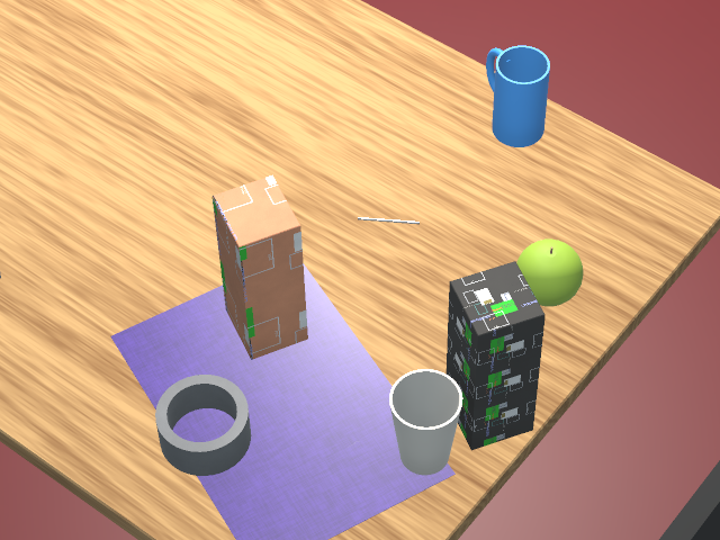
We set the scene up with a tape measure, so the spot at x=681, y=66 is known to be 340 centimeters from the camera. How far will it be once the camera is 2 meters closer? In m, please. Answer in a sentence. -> That would be 1.4 meters.
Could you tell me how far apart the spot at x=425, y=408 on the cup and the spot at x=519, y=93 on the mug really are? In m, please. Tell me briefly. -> 0.44 meters
